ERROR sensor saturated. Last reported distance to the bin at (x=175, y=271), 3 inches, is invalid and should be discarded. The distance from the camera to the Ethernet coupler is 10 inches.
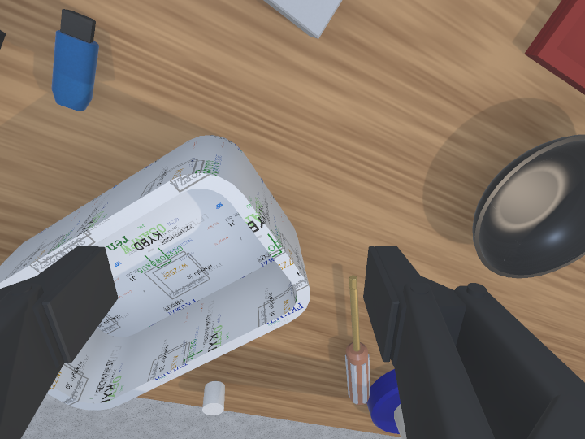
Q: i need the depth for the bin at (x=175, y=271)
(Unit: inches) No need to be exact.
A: Around 9 inches.
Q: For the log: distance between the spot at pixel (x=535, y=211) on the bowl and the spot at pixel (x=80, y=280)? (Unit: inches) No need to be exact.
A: roughly 11 inches
